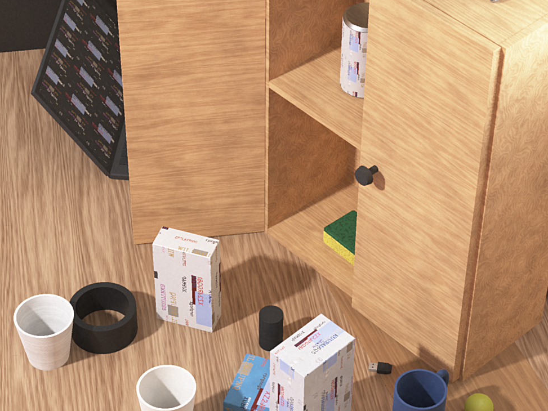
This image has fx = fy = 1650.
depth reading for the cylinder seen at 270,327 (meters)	2.31
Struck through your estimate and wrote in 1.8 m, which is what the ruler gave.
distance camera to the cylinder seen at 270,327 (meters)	1.8
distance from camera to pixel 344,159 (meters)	2
